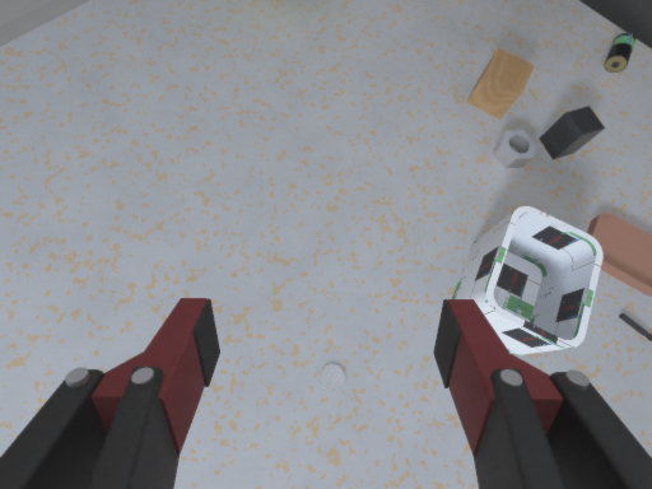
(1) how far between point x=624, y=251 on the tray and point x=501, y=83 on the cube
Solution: 23.3 centimetres
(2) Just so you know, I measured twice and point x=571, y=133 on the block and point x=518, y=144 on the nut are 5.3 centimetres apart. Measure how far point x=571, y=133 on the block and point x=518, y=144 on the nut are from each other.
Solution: 5.3 centimetres
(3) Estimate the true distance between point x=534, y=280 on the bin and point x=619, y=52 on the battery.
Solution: 35.5 centimetres
